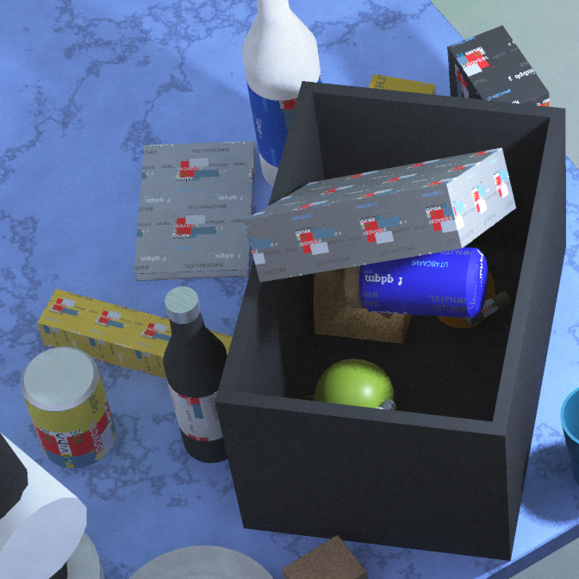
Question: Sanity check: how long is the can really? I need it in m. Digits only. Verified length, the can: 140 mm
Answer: 0.14

